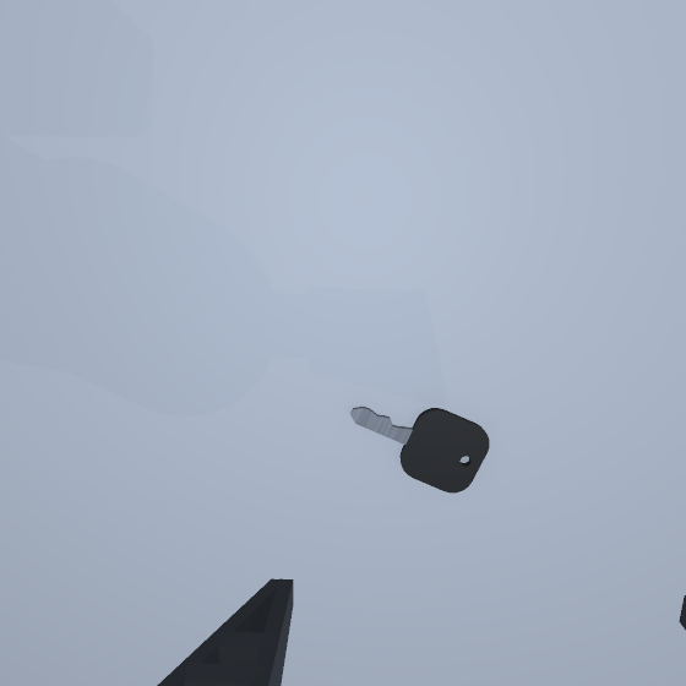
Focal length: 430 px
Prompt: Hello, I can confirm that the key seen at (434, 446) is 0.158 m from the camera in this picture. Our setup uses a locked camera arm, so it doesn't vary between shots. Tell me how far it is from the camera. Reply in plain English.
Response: The z-distance from the camera to the key seen at (434, 446) is 0.158 m.

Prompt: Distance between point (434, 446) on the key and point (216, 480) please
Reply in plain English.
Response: As the crow flies, point (434, 446) on the key to point (216, 480) is 0.085 m.

